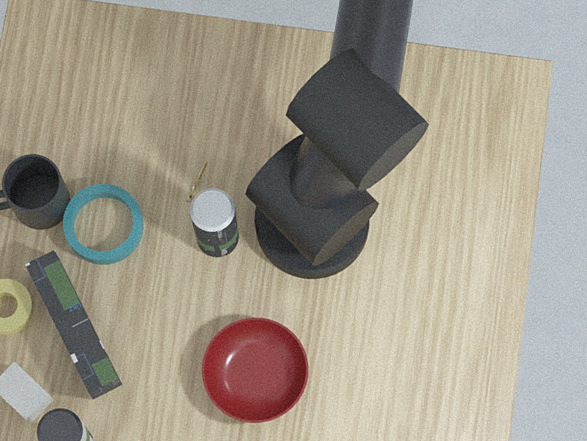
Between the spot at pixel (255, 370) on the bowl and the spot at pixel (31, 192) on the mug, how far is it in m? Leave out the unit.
0.36
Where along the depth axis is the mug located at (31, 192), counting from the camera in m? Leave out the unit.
2.34
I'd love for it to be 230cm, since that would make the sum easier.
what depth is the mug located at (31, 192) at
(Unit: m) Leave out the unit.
2.34
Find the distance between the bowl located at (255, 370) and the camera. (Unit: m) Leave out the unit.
2.28
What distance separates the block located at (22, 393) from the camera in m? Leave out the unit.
2.24
